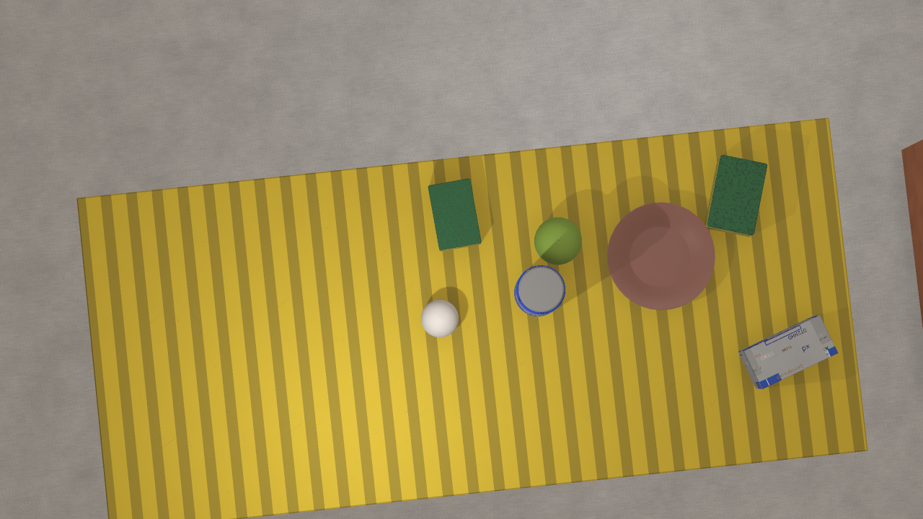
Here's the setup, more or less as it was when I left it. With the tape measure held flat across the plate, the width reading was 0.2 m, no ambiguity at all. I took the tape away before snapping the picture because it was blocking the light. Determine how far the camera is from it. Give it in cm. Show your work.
Actual span = 20.0 cm, as given
Endpoints: (607, 256), (714, 256)
Apparent span = 714 − 607 = 107 px
Focal length ≈ 2160 px
Distance from the camera = focal length × actual span ÷ apparent span = 2160 × 20.0 ÷ 107 = 403.7 cm
